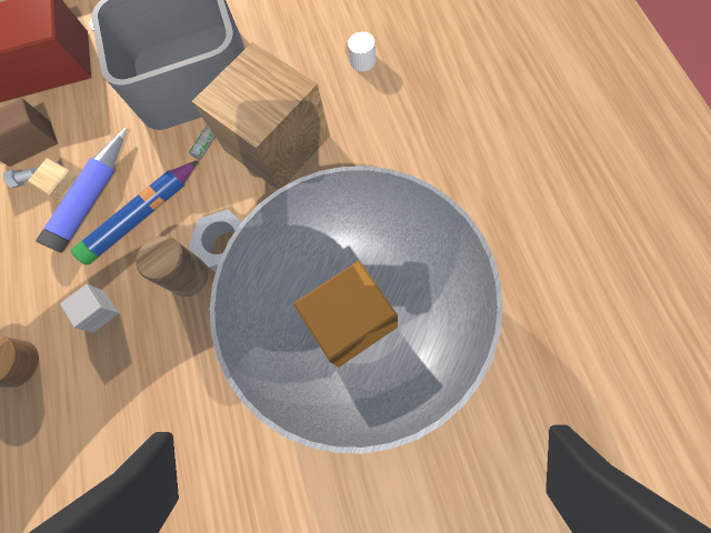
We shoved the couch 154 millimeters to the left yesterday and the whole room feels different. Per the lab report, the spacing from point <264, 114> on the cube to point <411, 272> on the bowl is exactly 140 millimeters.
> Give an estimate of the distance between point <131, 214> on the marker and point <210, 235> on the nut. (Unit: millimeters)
roughly 61 millimeters
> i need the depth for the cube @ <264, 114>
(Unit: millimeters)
roughly 286 millimeters
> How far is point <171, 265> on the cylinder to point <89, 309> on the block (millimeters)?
roughly 72 millimeters
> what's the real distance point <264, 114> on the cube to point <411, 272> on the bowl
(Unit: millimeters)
140 millimeters
